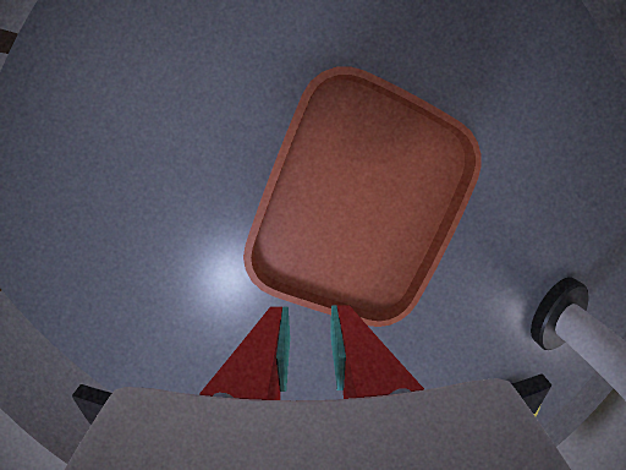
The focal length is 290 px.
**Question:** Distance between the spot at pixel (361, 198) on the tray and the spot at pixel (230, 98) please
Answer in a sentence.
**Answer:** That's roughly 11.6 centimetres.

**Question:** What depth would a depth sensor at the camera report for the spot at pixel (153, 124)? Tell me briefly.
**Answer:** Roughly 18.1 centimetres from the viewpoint.

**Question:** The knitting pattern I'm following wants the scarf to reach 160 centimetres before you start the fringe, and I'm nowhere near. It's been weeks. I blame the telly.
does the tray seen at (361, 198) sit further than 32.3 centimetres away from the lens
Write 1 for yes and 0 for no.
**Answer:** 0

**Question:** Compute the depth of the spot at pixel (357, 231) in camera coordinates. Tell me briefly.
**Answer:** 20.9 centimetres from the camera.

